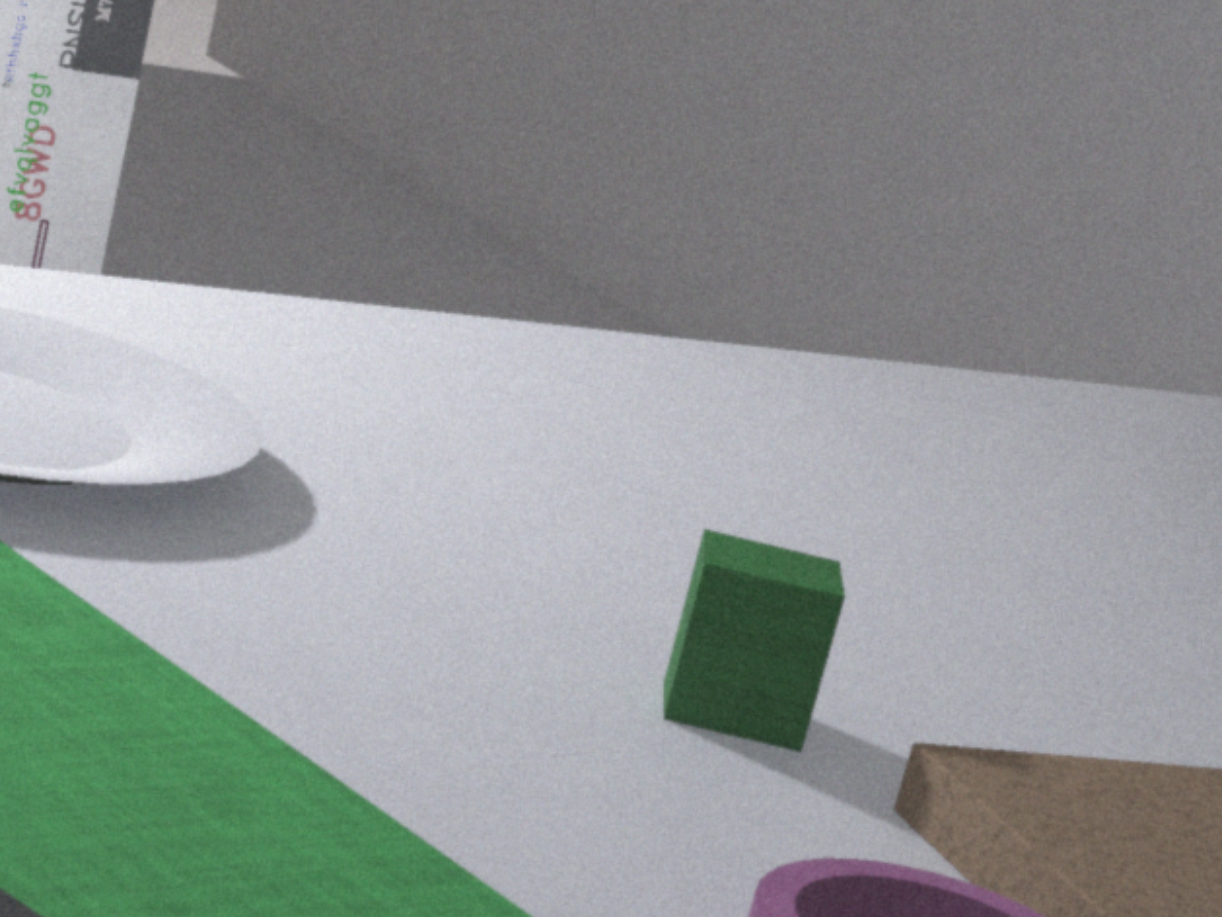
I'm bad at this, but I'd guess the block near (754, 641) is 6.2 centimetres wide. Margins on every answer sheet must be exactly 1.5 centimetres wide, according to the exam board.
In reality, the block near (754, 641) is 4.8 centimetres wide.
